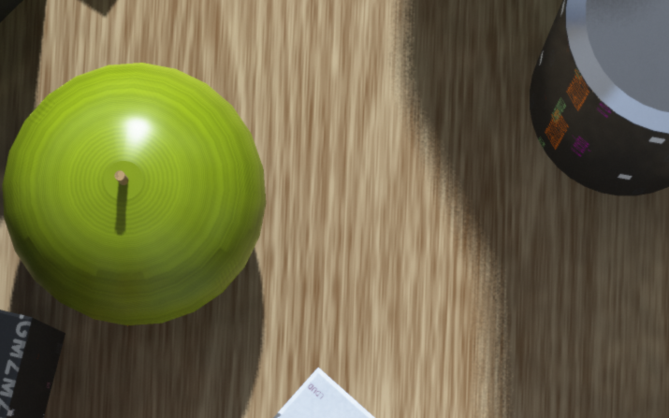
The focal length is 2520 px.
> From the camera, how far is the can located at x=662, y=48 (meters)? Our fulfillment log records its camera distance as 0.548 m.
0.548 m from the camera.
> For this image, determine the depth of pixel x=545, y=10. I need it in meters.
Depth: 0.682 m.
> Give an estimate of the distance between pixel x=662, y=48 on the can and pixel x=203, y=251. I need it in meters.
I get 0.136 m.
